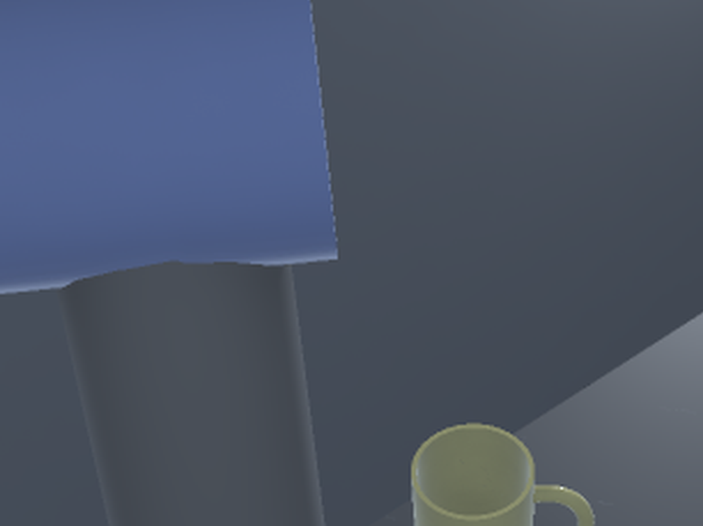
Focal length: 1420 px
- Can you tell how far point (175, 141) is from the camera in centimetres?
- Around 40.8 cm.
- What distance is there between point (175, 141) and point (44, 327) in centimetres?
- Around 71.2 cm.
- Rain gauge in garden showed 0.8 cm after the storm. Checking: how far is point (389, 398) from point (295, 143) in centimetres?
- Around 101.8 cm.
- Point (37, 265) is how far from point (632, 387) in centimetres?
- Around 63.7 cm.
